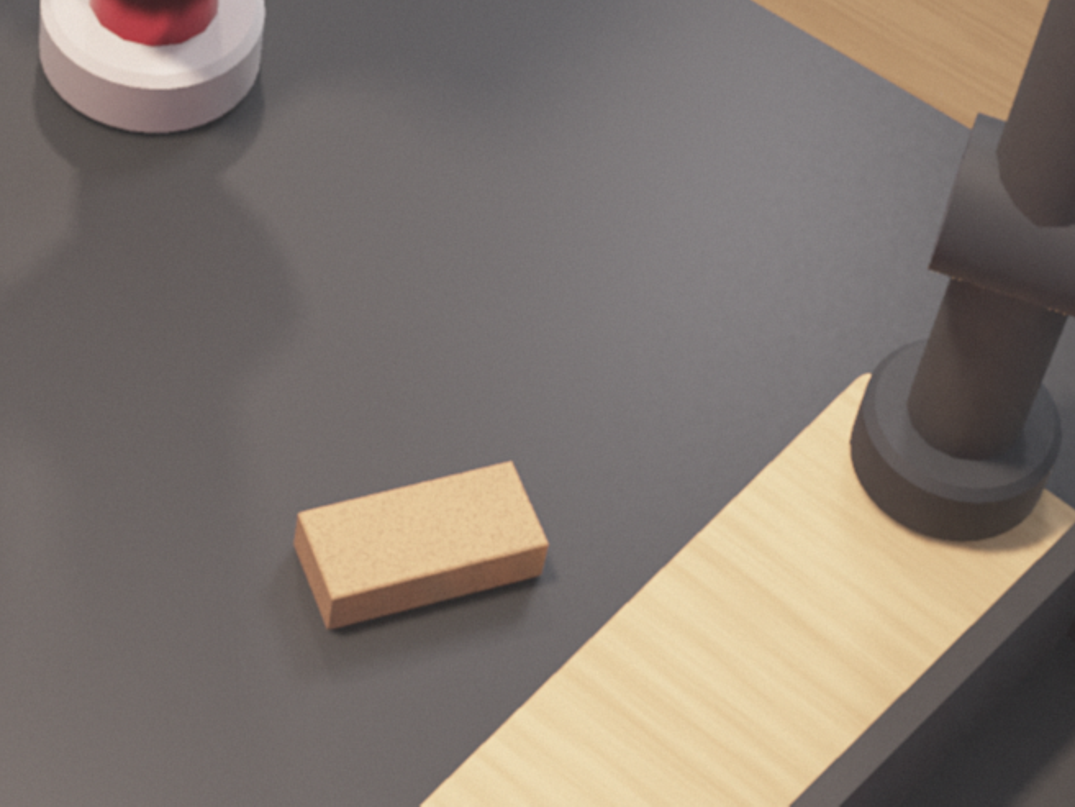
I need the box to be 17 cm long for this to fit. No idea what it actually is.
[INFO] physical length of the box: 9 cm
